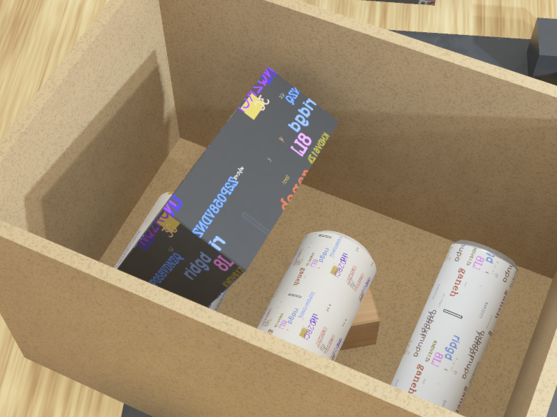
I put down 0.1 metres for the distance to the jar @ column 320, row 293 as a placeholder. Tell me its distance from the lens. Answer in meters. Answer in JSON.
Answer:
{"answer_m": 0.696}
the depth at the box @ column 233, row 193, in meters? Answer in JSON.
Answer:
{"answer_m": 0.654}
